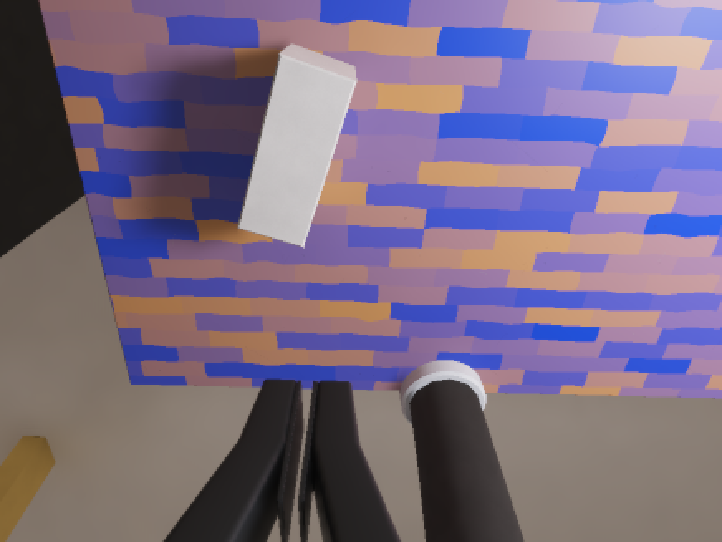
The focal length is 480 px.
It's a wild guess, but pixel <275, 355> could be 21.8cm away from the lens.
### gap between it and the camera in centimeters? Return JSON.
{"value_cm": 49.8}

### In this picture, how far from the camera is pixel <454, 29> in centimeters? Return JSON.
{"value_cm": 35}

